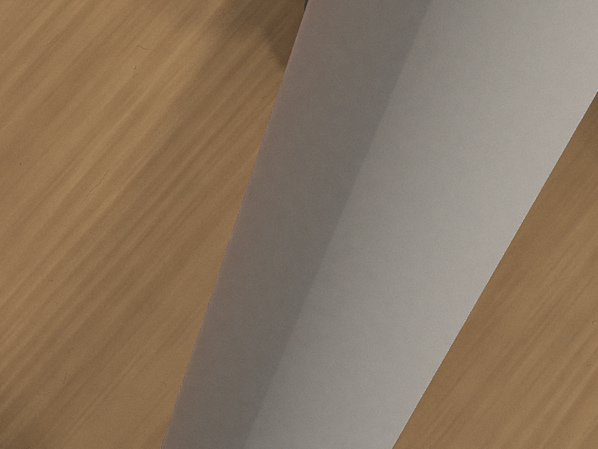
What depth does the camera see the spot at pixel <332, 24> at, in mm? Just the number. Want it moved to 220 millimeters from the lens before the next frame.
178
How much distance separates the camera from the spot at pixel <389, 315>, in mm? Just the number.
202
